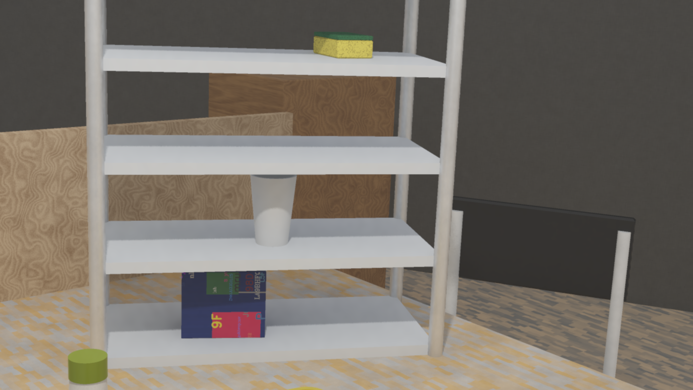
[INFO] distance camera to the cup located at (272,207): 1.36 m.
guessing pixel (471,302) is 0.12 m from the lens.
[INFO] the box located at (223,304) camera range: 1.38 m.
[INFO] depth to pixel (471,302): 4.18 m.
